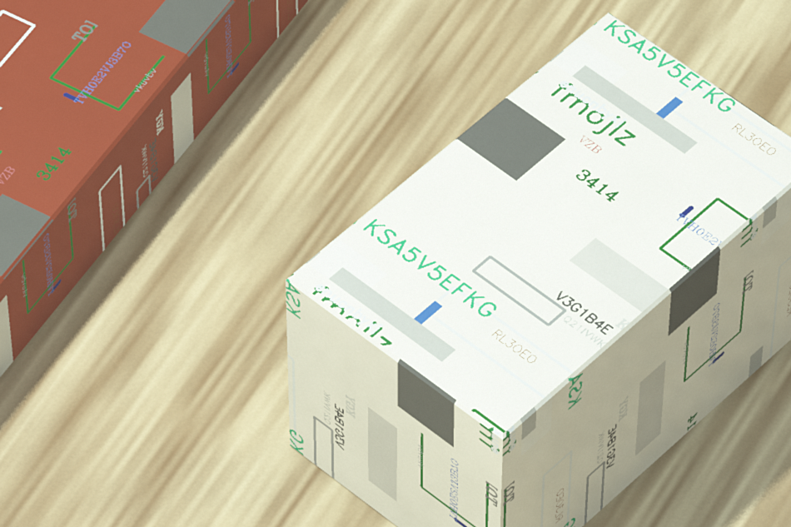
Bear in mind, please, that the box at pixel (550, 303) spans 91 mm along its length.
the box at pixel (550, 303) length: 91 mm
